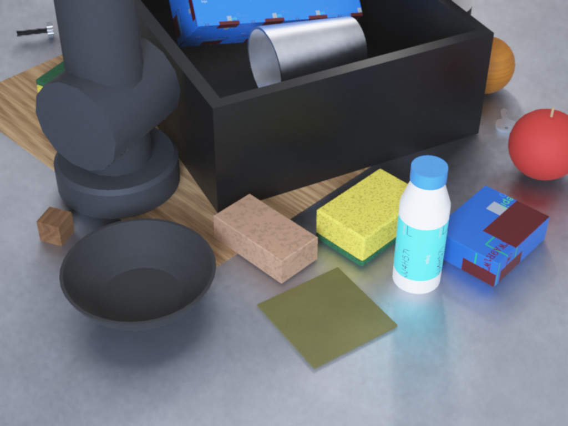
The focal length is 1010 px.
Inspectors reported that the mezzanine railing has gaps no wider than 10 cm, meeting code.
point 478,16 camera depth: 126 cm
